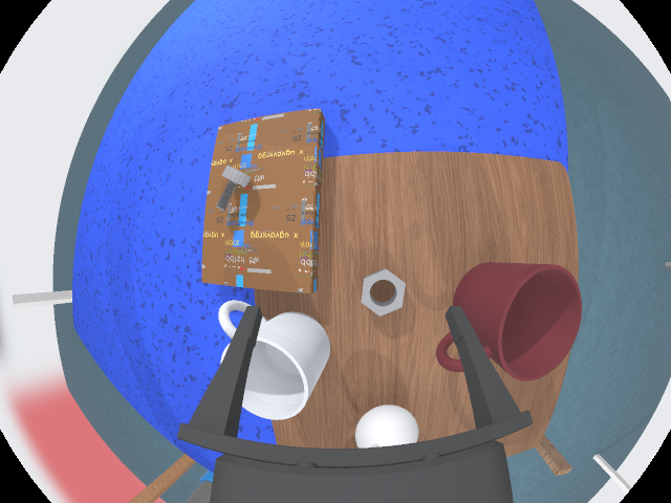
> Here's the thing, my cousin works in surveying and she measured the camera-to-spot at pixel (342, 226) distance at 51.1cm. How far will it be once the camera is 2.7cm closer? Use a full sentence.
That would be 48.4cm.
